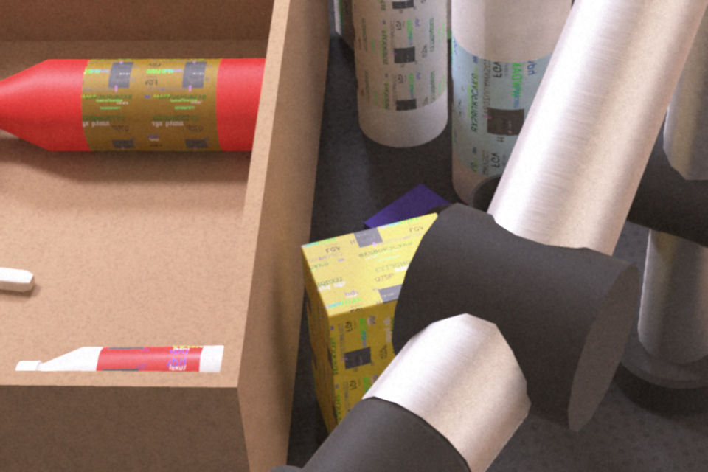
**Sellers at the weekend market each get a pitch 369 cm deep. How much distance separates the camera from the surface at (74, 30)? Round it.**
Around 143 cm.

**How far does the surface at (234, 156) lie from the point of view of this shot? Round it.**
The depth is 131 cm.

